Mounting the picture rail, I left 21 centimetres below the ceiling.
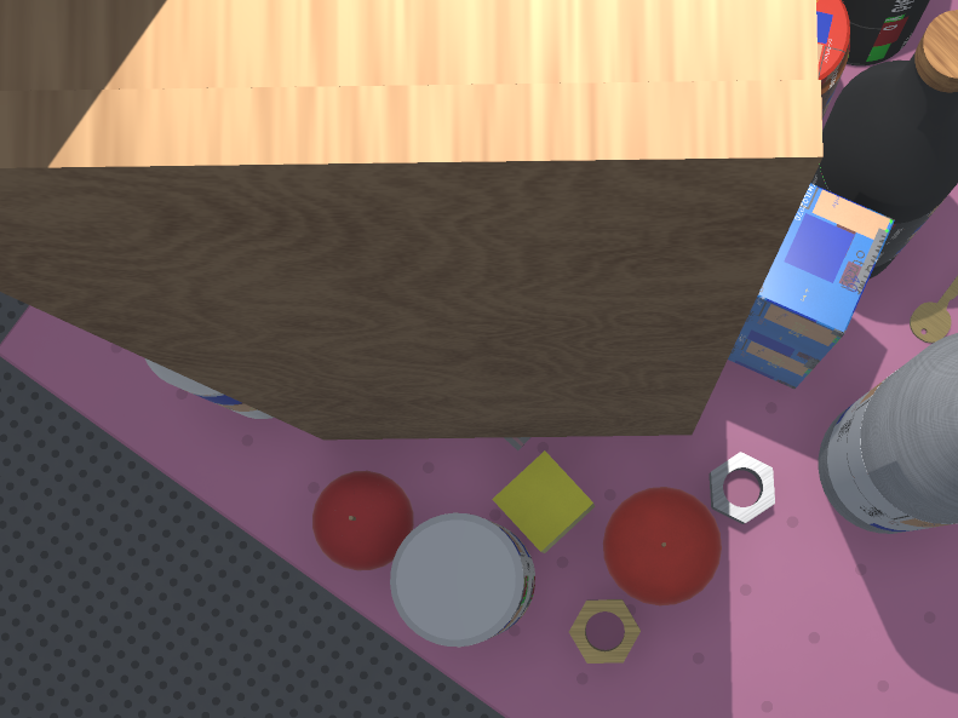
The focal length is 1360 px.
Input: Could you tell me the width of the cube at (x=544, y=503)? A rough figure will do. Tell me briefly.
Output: About 4 centimetres.
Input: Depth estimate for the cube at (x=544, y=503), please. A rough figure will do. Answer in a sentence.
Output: The camera is 82 centimetres from the cube at (x=544, y=503).
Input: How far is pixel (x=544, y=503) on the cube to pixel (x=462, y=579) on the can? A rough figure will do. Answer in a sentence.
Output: My estimate is 9 centimetres.
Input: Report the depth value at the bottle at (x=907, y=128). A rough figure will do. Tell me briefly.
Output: Estimated at 64 centimetres.
